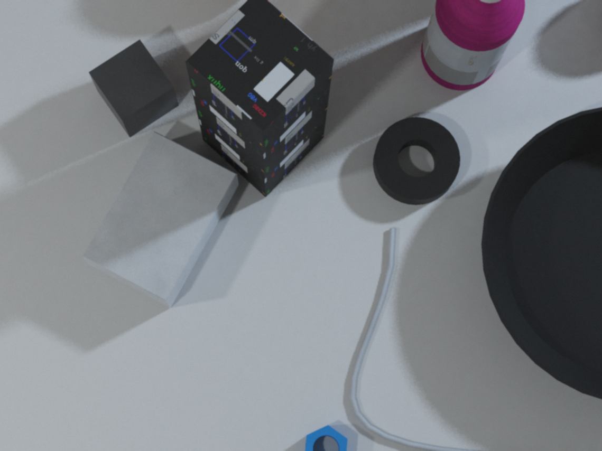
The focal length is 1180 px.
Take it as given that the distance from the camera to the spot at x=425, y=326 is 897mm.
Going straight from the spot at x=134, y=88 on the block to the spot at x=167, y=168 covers 65mm.
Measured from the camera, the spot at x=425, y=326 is 897mm away.
